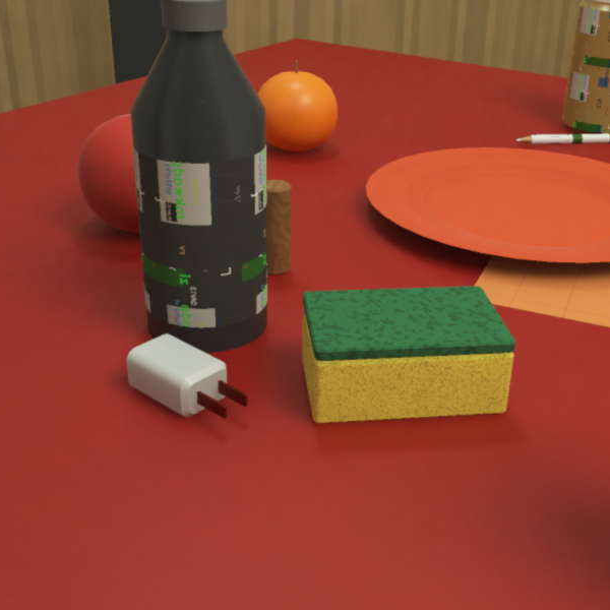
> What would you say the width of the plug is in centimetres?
Looks like 3 centimetres.
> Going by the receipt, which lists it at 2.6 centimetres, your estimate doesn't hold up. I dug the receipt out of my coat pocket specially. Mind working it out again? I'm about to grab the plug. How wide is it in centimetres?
You said it's 2.6 centimetres.
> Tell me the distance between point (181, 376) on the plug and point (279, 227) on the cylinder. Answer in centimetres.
13.5 centimetres
